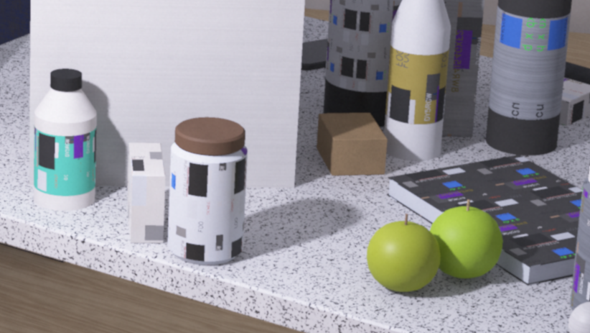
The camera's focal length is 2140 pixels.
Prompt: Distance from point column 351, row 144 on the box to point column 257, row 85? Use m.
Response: 0.13

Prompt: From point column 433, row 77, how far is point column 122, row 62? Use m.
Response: 0.33

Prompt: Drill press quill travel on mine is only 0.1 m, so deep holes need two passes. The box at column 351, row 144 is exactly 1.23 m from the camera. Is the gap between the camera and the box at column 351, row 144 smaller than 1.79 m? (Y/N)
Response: Y

